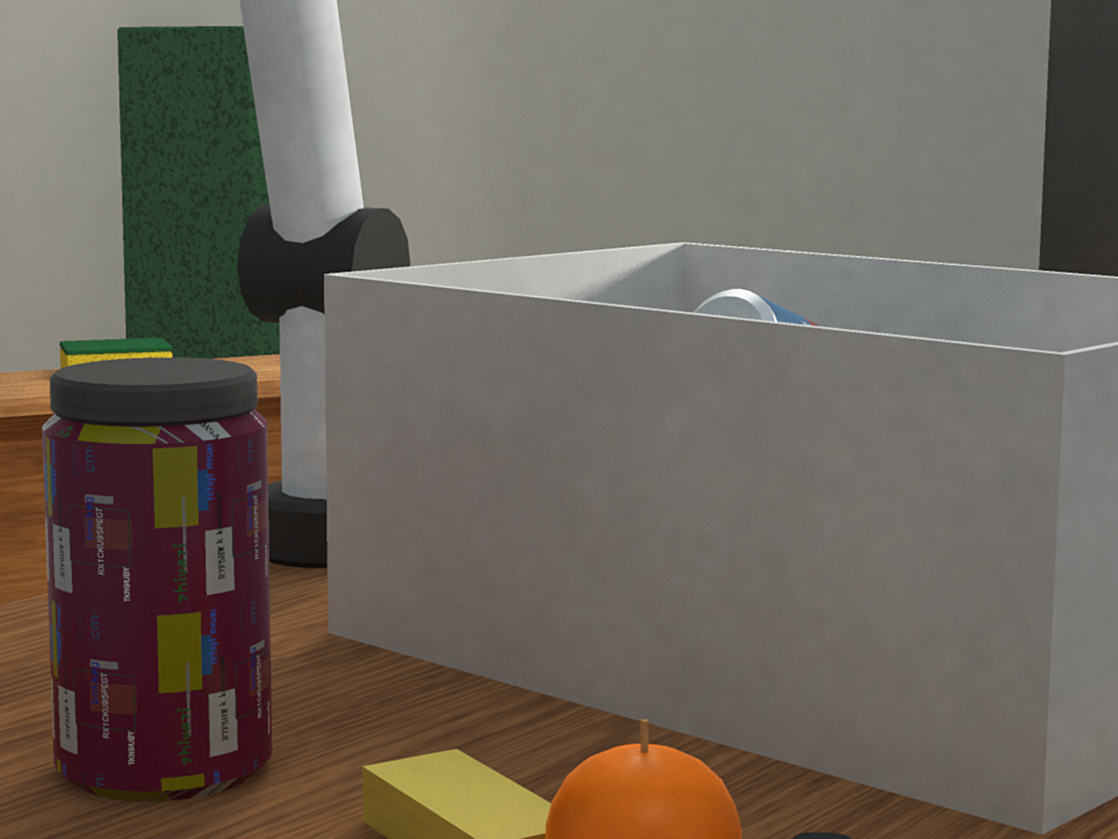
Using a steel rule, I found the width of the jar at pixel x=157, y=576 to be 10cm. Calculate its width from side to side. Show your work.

Real size ≈ 10.0 cm (as stated)
Answer: 10.0 cm
